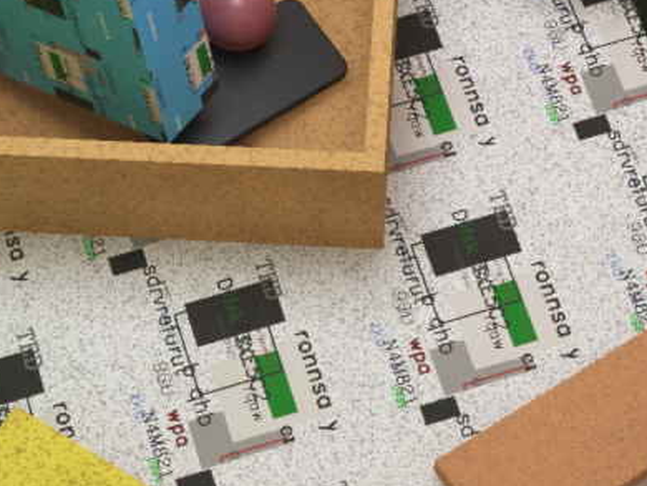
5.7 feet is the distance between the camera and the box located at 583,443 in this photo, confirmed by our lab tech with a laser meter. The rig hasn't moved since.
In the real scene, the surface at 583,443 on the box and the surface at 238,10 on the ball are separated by 1.5 feet, point to point.
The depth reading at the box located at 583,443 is 5.7 feet.
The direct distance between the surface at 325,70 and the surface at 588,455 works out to 1.3 feet.
